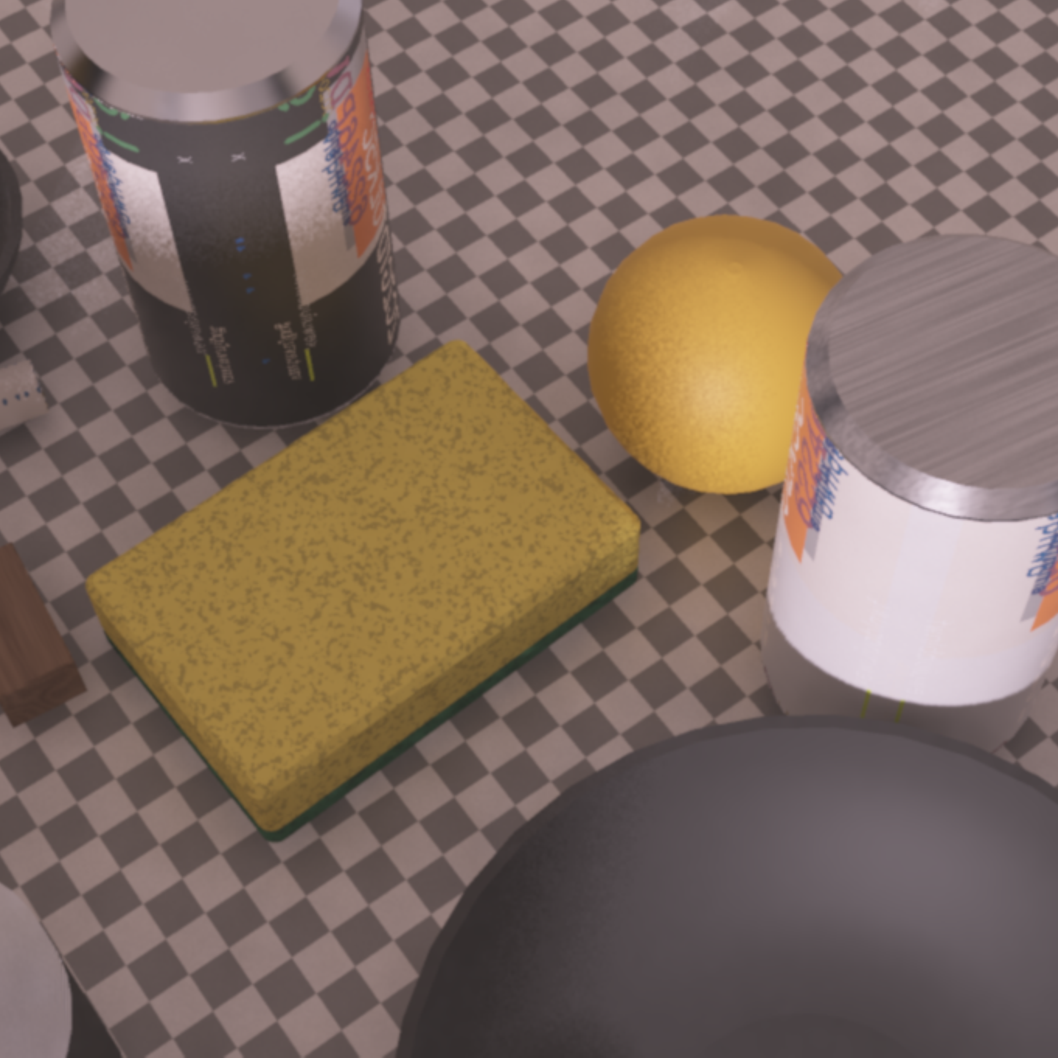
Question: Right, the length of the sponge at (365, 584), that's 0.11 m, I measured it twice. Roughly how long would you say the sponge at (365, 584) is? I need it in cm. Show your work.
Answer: Real span = 11.0 cm (given)
So the length is 11.0 cm.
